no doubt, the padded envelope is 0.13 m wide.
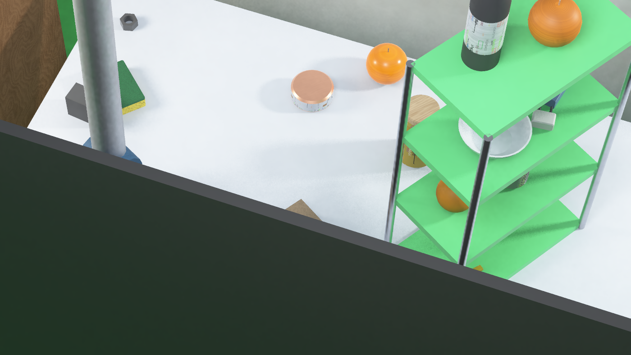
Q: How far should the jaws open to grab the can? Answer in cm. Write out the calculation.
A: Depth: about 295.1 cm
Edge pixels: (290, 91), (333, 91)
Apparent size = 333 - 290 = 43 px
Focal length: about 1500 px
Actual size = depth * apparent size / focal length = 295.1 * 43 / 1500 = 8.5 cm
